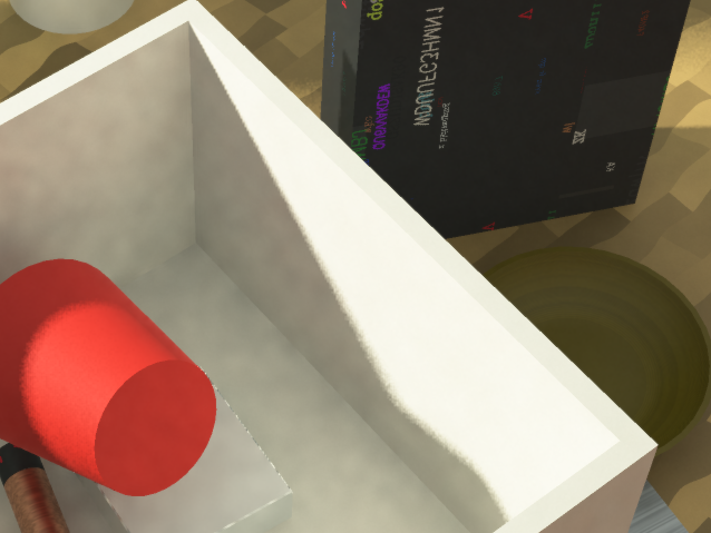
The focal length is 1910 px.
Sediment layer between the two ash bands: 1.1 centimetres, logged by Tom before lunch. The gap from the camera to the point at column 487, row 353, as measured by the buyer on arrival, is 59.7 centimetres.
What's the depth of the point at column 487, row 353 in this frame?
The camera is 59.7 centimetres from the point at column 487, row 353.
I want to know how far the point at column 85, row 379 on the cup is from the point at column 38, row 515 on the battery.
It comes to 7.9 centimetres.
